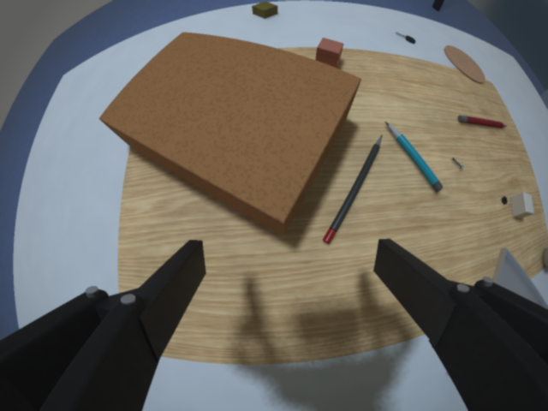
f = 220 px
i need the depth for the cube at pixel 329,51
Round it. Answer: 0.22 meters
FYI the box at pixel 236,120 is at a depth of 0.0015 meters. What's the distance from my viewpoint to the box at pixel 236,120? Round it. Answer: It looks closer to 0.15 meters, so I'd double-check that 0.0015 meters.
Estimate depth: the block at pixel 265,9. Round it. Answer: 0.26 meters
